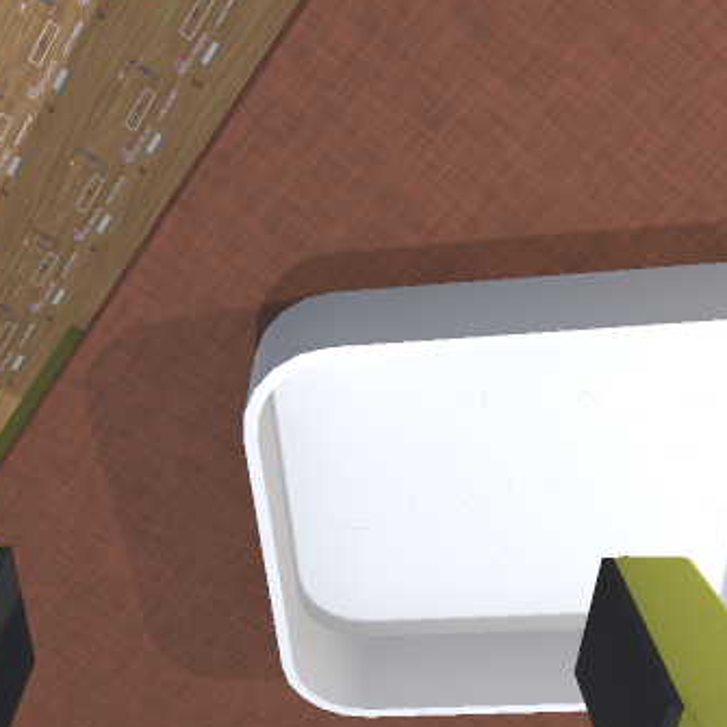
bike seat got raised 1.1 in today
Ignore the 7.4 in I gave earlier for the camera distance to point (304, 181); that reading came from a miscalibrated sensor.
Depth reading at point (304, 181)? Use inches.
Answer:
10.1 in from the camera.
